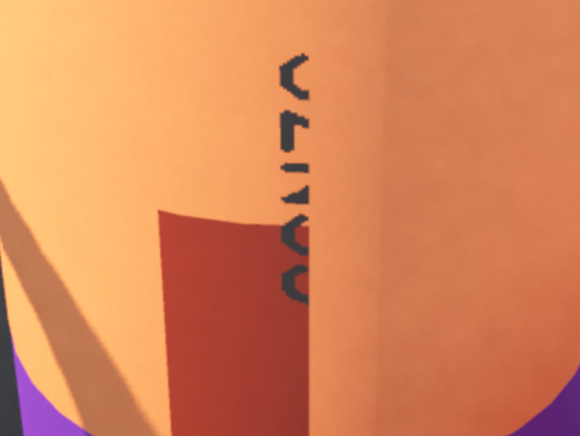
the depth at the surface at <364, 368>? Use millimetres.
175

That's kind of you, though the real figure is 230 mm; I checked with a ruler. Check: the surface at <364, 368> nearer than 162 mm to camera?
No.

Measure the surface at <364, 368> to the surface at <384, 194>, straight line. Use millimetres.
29

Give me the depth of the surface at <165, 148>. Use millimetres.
213

